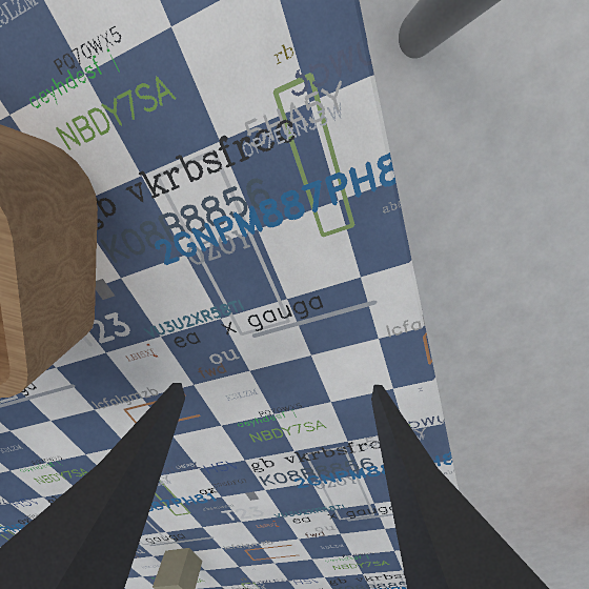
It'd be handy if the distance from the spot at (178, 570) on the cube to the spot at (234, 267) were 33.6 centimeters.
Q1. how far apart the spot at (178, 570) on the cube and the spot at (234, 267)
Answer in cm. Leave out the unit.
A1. 31.5

